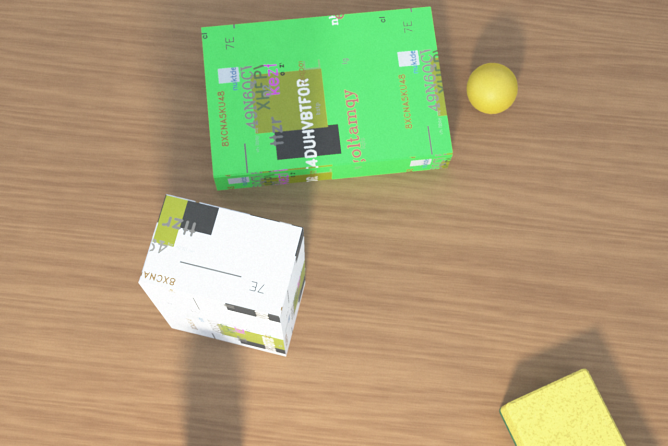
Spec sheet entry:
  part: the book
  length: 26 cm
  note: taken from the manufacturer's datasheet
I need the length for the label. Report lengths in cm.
26 cm.

